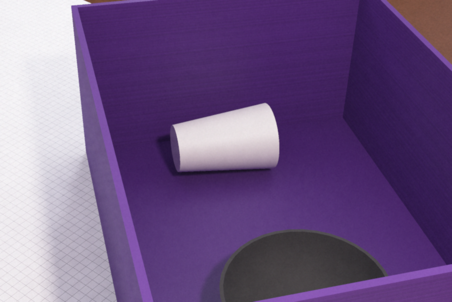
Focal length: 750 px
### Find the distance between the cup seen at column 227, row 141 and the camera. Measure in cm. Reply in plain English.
The depth is 74 centimetres.

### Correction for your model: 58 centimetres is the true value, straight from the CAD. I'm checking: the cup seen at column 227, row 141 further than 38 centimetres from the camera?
yes

